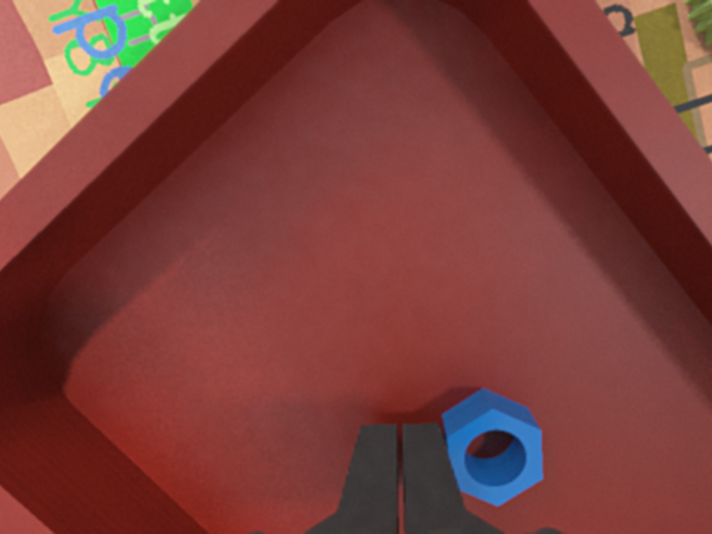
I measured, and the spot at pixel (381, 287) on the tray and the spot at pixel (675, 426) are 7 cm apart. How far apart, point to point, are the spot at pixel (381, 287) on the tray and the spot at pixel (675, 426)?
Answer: I'll go with the given 7 cm.
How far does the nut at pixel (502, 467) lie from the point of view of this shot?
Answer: The camera is 10 cm from the nut at pixel (502, 467).
